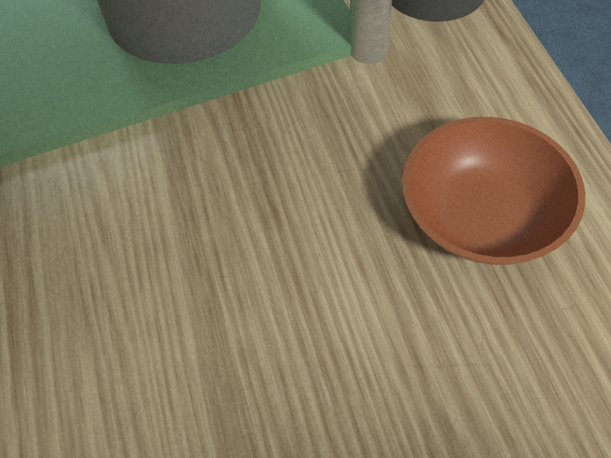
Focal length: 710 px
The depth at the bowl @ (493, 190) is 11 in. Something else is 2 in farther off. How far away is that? 13 in
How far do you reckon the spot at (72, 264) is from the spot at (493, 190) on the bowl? 6.6 in
